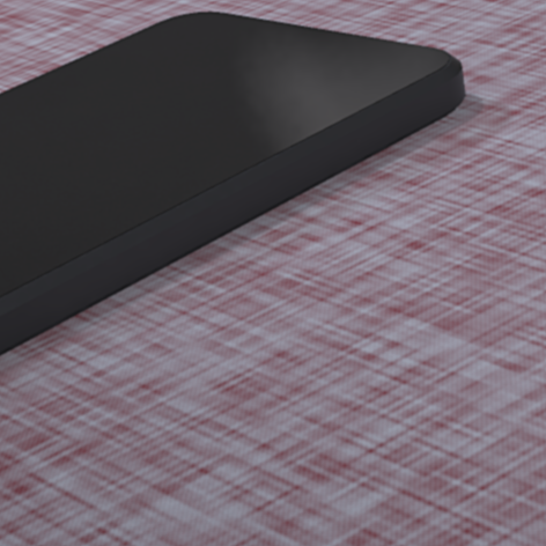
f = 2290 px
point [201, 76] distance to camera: 39 cm.
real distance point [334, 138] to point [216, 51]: 5 cm.
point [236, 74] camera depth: 38.8 cm.
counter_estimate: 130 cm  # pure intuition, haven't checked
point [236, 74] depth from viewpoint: 38.8 cm.
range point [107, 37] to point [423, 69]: 8.9 cm.
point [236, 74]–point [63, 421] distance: 10.5 cm.
